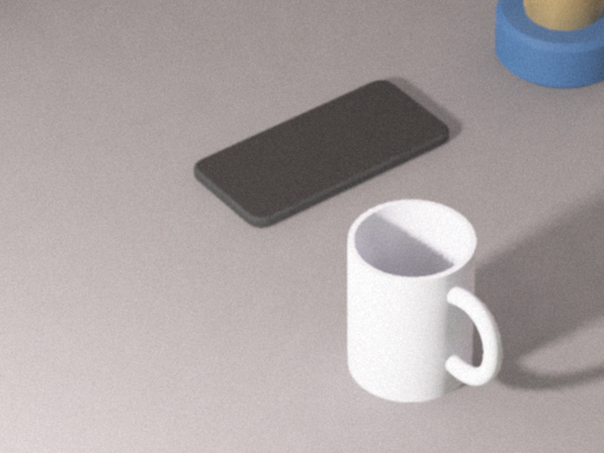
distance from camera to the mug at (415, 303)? around 1.7 metres
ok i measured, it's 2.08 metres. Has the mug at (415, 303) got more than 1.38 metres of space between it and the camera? yes
